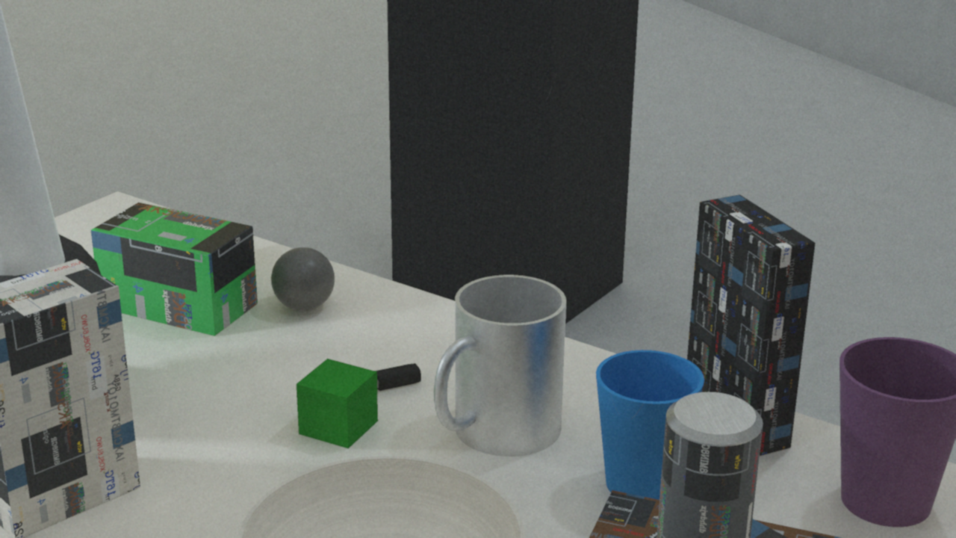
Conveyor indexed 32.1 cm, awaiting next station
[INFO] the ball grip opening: 5.5 cm.
